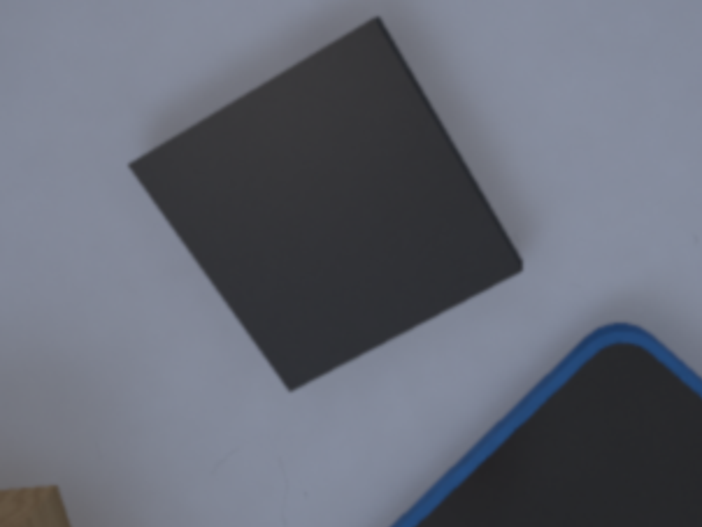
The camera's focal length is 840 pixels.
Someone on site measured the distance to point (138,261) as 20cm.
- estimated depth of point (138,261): 20cm.
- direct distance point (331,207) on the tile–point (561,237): 5cm.
